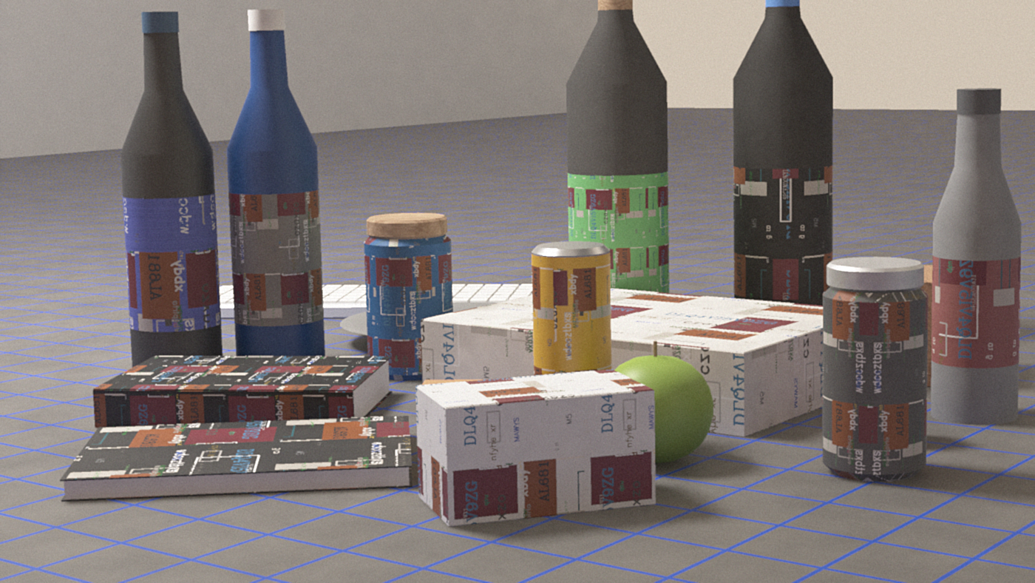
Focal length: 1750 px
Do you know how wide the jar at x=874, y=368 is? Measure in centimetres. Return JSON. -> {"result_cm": 6.2}
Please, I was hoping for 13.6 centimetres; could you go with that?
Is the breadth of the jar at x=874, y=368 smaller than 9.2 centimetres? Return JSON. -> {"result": true}
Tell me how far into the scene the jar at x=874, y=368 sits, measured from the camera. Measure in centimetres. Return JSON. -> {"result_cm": 105.2}
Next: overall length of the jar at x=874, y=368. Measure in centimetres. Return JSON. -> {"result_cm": 13.6}
